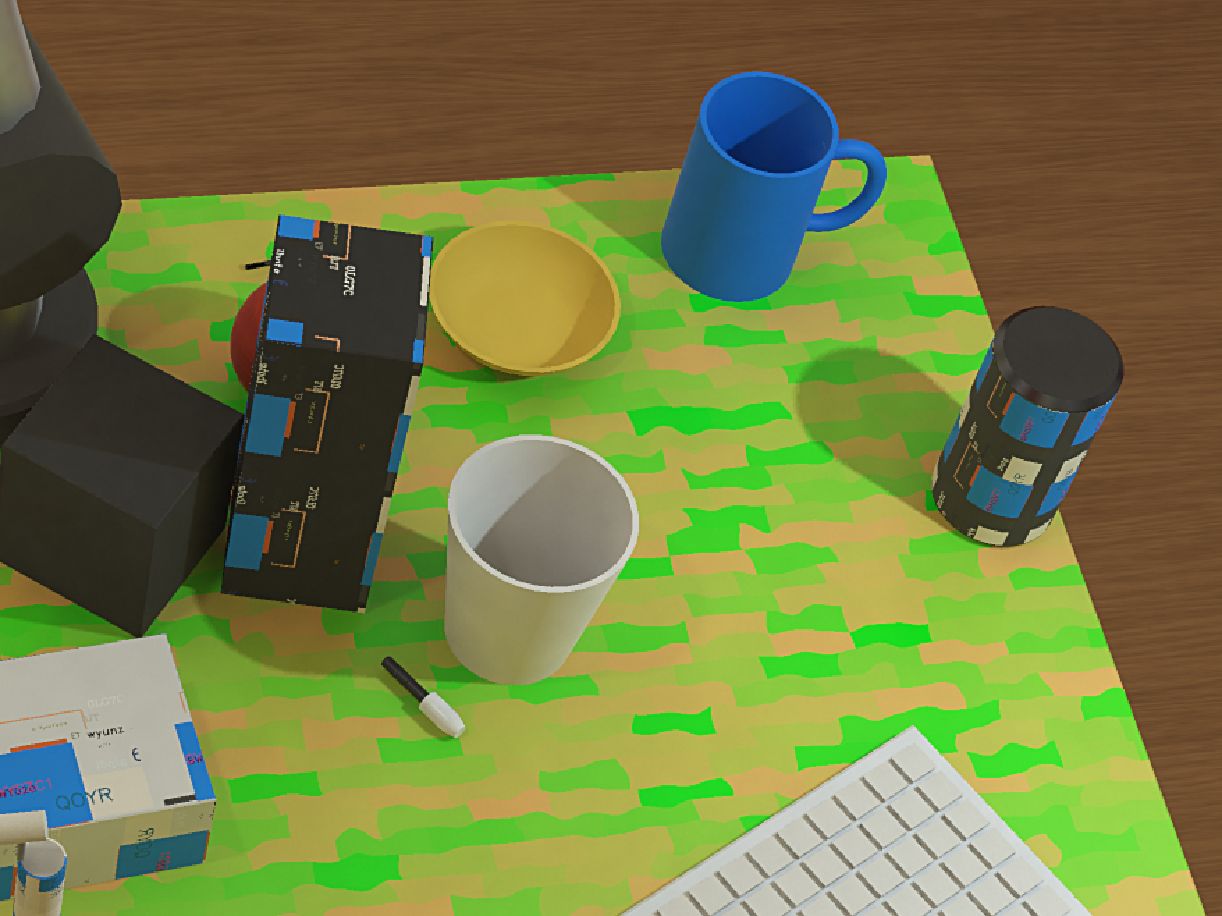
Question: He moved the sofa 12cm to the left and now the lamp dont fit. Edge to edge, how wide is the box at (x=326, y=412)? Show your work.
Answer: Distance ≈ 156.0 cm
Edge pixels: (246, 401), (407, 428)
Span in pixels = √((407 - 246)² + (428 - 401)²) = 163 px
Focal length ≈ 3430 px
Actual span = distance · span in pixels / focal length = 156.0 · 163 / 3430 = 7.4 cm
